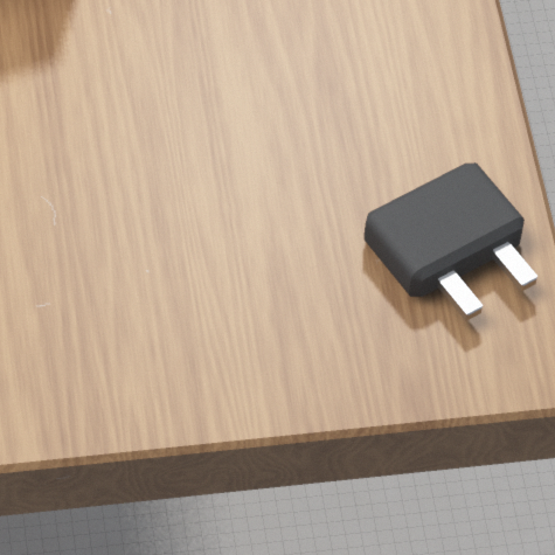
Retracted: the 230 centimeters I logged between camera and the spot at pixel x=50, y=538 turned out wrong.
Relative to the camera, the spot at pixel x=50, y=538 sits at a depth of 197.9 centimeters.
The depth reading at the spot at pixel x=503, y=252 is 102 centimeters.
